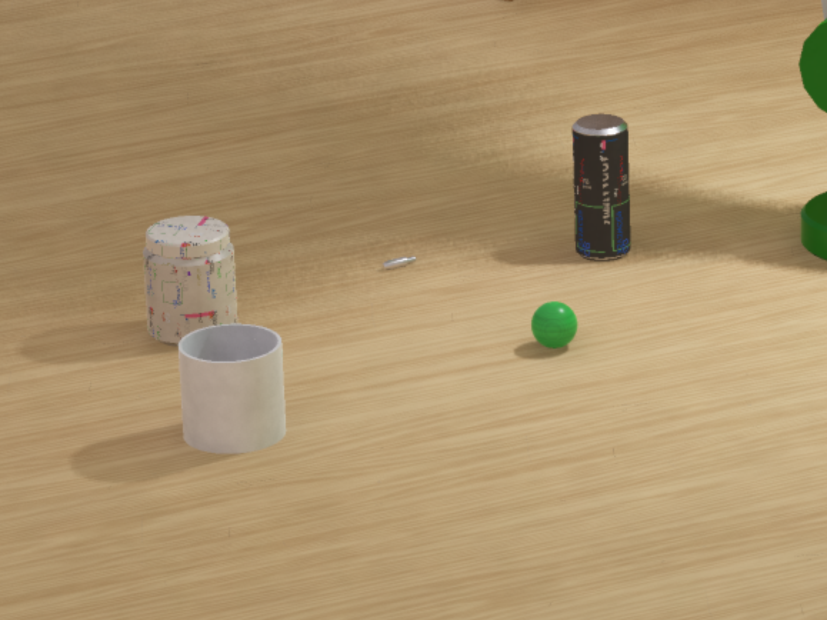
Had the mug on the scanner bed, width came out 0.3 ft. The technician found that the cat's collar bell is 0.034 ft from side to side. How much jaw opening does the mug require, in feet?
0.3 ft
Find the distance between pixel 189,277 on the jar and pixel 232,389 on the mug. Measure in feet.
about 0.8 ft
